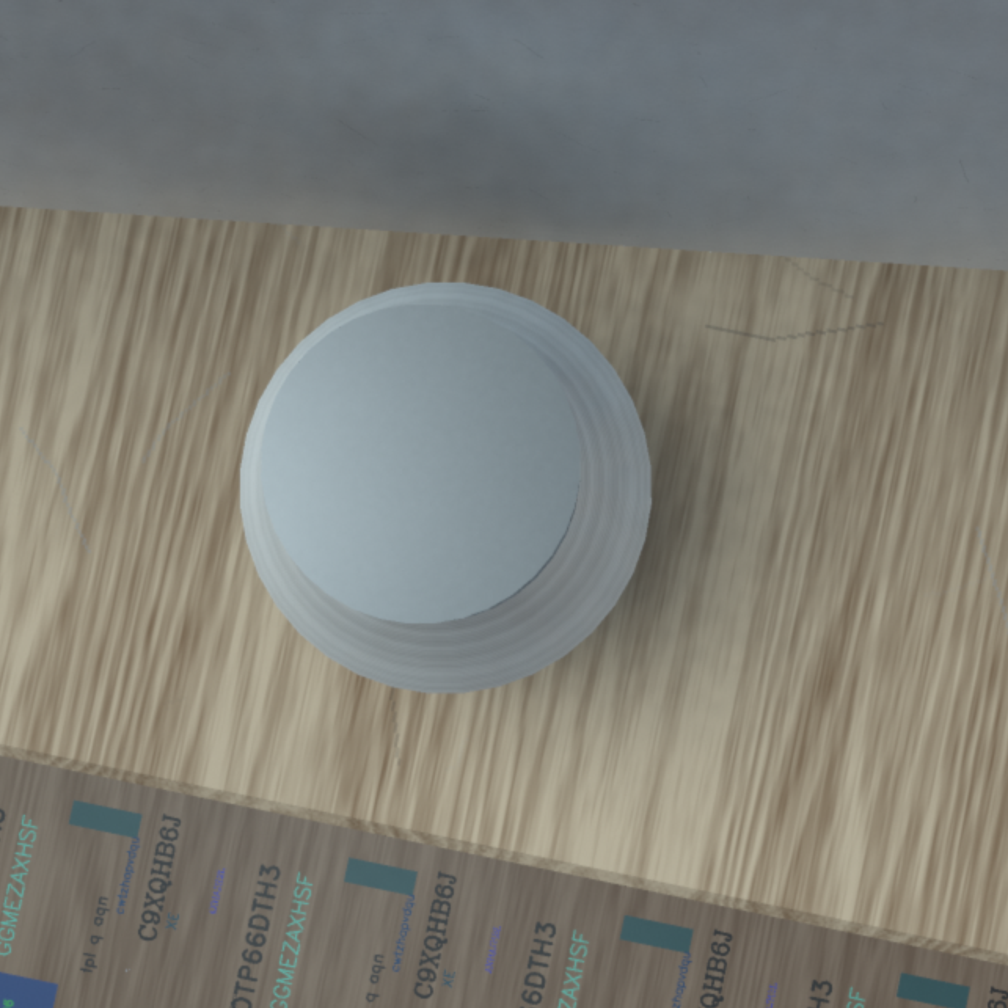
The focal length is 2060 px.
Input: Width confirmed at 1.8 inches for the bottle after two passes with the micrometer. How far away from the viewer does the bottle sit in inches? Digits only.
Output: 7.6
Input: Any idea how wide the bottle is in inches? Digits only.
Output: 1.8
